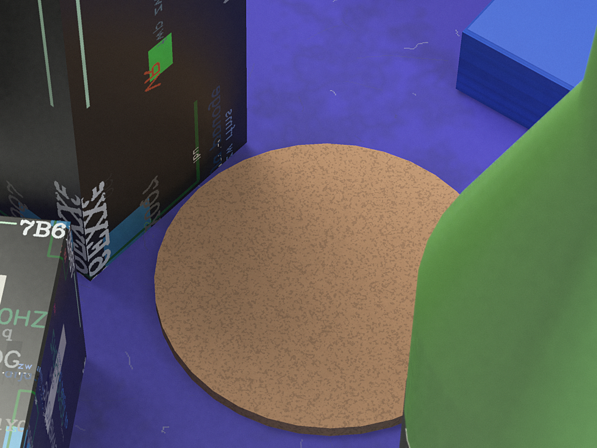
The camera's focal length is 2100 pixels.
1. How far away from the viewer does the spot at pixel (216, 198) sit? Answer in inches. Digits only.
24
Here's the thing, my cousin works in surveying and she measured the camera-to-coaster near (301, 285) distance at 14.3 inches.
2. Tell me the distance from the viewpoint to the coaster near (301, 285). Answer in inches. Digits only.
14.3
